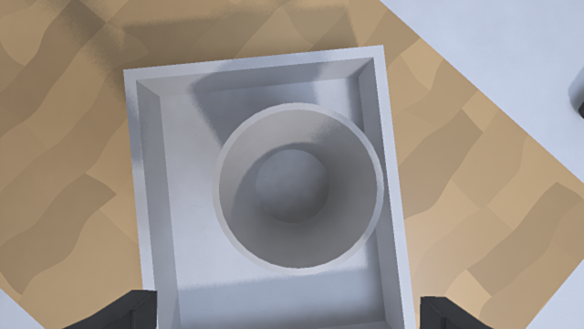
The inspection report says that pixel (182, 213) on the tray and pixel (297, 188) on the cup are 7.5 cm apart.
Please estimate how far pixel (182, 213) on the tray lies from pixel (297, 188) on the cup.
According to the information above, 7.5 cm.
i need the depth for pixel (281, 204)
24.9 cm from the camera.
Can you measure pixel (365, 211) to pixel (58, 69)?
It comes to 21.6 cm.
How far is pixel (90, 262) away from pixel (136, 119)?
It comes to 10.6 cm.
